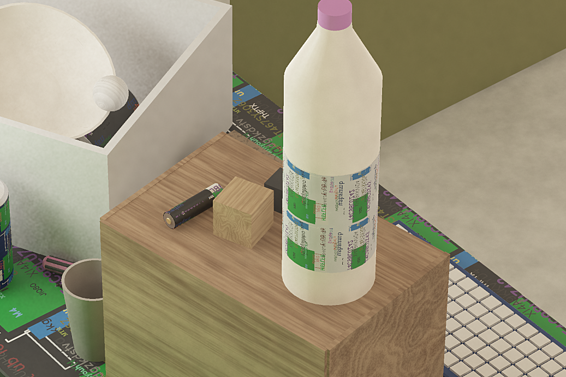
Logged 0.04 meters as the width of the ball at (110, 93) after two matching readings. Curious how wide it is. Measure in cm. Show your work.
Actual size: about 4.0 cm (from the question)
So the width is 4.0 cm.
